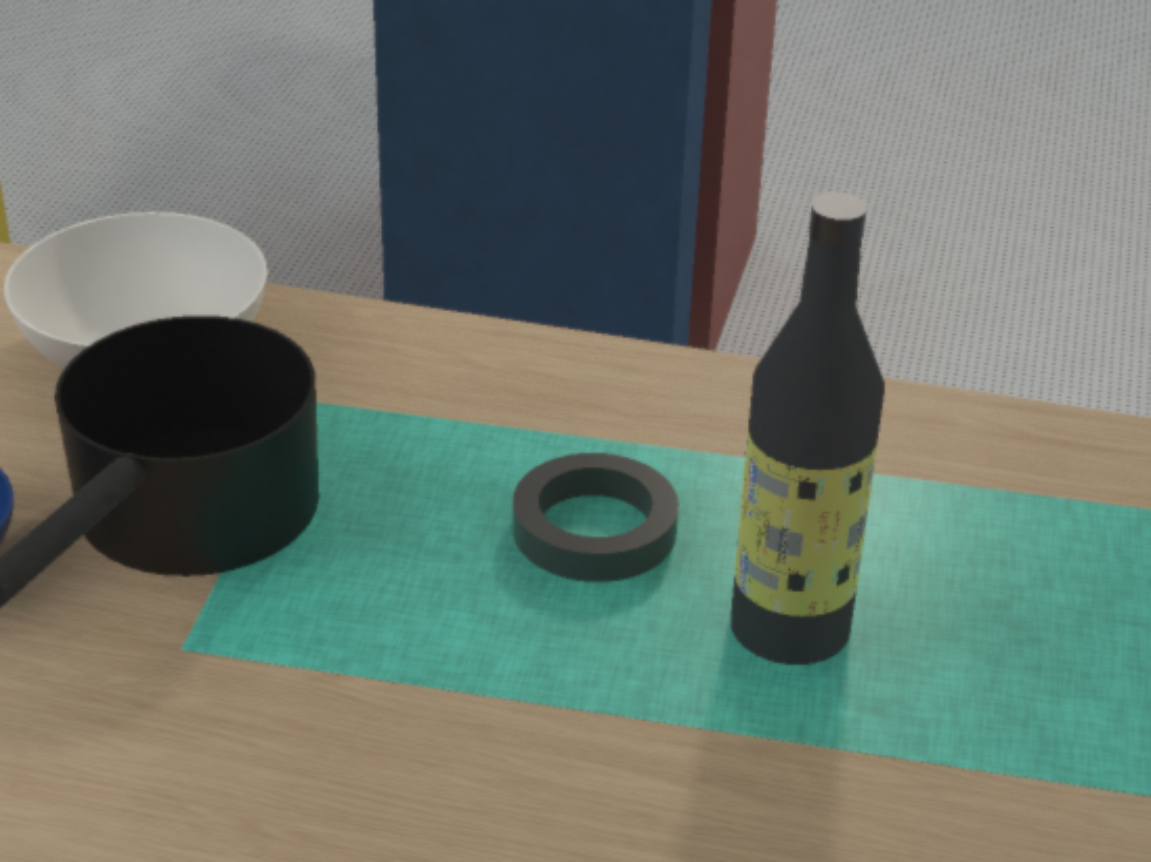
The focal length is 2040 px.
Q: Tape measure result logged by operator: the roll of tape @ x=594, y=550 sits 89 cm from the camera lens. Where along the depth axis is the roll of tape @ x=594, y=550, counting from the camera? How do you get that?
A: Distance from the camera ≈ 89.0 cm (your figure)
Answer: 89.0 cm
